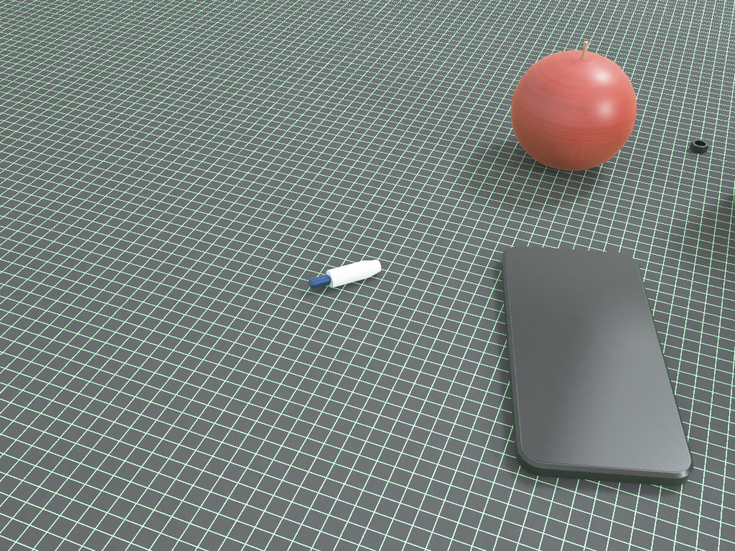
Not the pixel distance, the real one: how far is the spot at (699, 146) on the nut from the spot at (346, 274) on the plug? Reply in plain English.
~26.7 centimetres
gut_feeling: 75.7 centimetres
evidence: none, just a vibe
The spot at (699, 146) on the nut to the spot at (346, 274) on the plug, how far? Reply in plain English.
26.7 centimetres
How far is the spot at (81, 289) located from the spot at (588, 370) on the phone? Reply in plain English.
Roughly 25.4 centimetres.
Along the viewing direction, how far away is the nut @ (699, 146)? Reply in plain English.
Looks like 55.6 centimetres.
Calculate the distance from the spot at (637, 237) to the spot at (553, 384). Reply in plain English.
They're about 14.2 centimetres apart.
